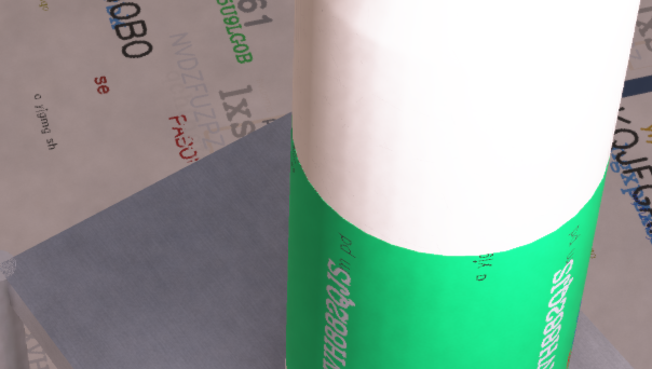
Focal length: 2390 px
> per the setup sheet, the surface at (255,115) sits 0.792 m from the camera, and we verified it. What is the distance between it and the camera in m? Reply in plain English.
The surface at (255,115) has a depth from the camera of 0.792 m.
